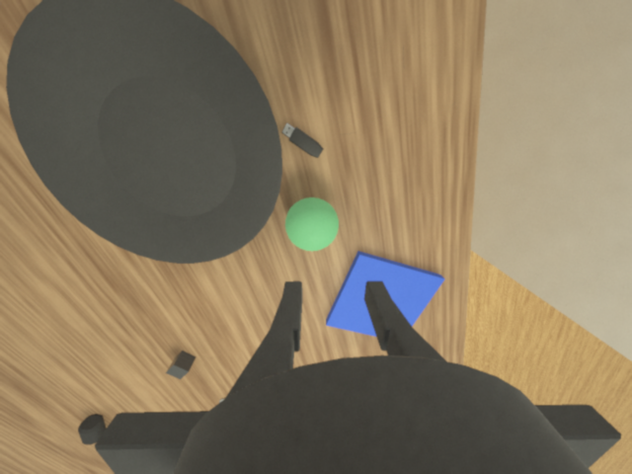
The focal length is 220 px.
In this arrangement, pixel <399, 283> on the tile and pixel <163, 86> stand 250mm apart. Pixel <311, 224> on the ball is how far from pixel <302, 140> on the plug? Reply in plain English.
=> Straight-line distance, pixel <302, 140> on the plug to pixel <311, 224> on the ball: 64mm.
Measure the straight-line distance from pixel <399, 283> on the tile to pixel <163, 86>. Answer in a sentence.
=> Taking depth into account, pixel <399, 283> on the tile and pixel <163, 86> are 250mm apart.
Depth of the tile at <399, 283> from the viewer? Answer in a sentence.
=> Along the camera's viewing axis, the tile at <399, 283> is 218mm out.
